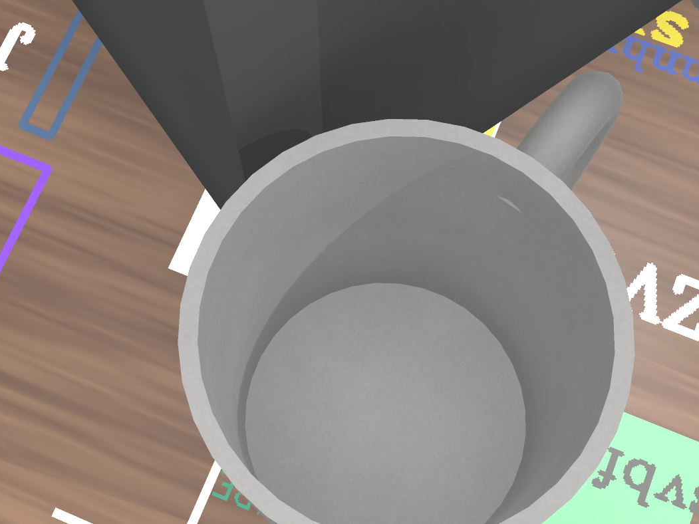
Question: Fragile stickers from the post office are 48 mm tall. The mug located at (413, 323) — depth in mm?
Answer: Around 272 mm

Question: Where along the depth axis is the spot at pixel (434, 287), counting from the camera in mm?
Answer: Around 270 mm

